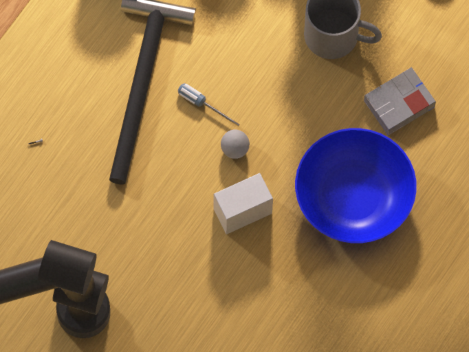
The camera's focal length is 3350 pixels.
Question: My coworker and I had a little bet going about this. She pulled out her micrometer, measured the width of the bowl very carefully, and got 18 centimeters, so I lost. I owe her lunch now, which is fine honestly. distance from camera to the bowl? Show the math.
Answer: True size ≈ 18.0 cm (your figure)
Edge pixels: (295, 185), (416, 185)
Size in pixels = 416 - 295 = 121 px
Distance from the camera = focal length × true size / size in pixels = 3350 × 18.0 / 121 = 498.3 cm
